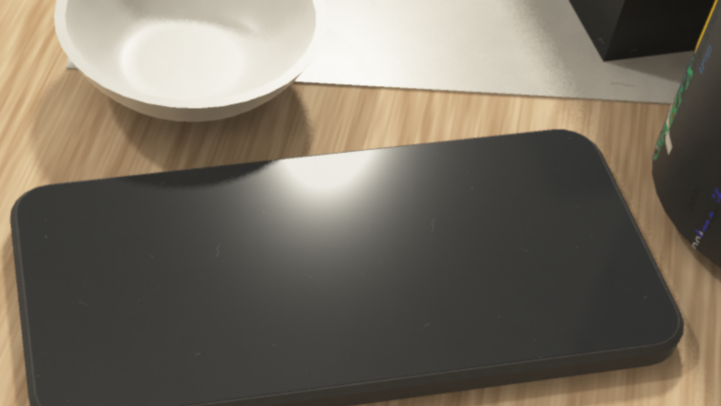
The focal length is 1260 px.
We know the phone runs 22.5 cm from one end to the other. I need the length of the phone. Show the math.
Real size = 22.5 cm, as given
There's nothing to calculate: the length is 22.5 cm.
